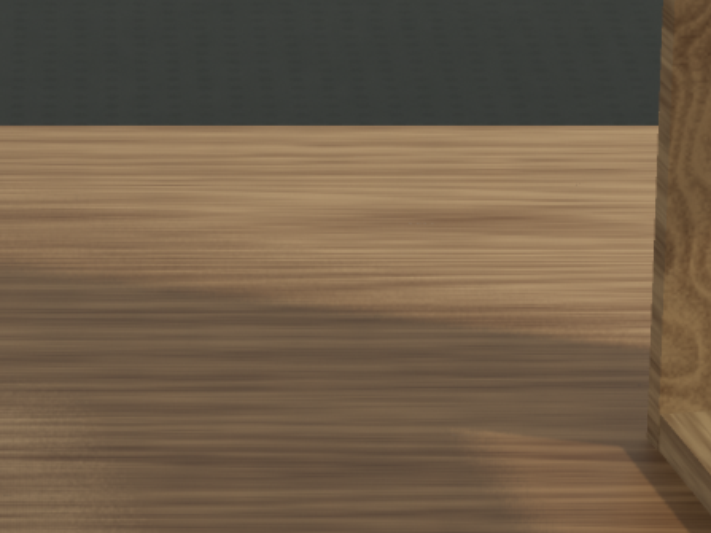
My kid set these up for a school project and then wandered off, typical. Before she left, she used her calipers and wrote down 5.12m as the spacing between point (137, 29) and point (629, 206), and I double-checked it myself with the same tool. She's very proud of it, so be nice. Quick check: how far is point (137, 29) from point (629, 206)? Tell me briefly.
5.12m, going by the figure you gave.
